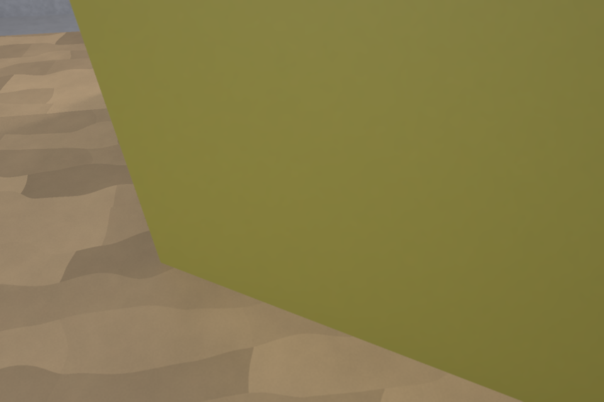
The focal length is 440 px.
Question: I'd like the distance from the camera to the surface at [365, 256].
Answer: roughly 17.7 centimeters

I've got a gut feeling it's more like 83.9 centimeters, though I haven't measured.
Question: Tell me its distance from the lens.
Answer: roughly 17.7 centimeters

